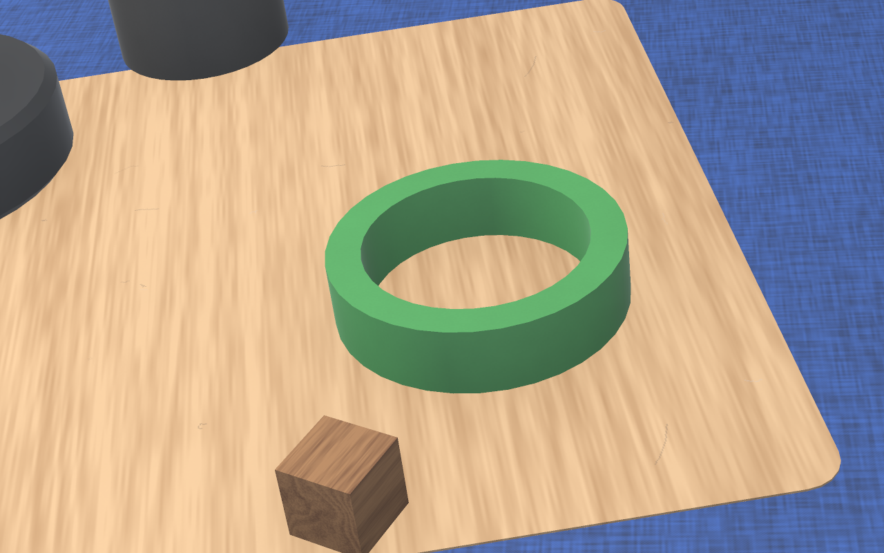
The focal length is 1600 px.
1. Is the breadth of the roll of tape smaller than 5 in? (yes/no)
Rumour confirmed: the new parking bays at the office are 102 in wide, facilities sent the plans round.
Yes.
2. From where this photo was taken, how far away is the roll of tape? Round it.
Roughly 19 in.
